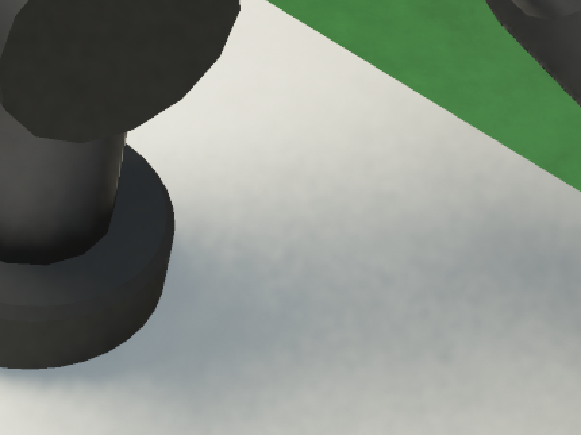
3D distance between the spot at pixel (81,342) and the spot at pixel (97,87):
0.121 m.
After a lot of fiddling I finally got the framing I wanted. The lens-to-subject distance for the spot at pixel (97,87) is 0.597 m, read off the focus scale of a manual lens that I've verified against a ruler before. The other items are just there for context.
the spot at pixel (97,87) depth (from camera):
0.597 m.
